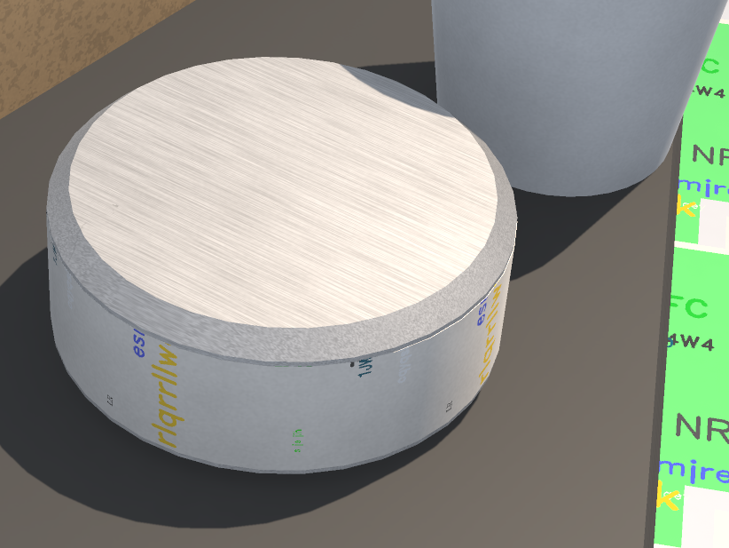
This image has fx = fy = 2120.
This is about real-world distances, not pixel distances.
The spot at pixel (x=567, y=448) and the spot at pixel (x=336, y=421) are 1.9 inches apart.
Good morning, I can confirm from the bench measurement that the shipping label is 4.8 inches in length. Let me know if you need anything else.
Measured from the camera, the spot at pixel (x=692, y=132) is 66.6 inches away.
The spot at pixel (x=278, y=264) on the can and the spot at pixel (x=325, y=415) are 1.1 inches apart.
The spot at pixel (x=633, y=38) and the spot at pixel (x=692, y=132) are 51.3 inches apart.
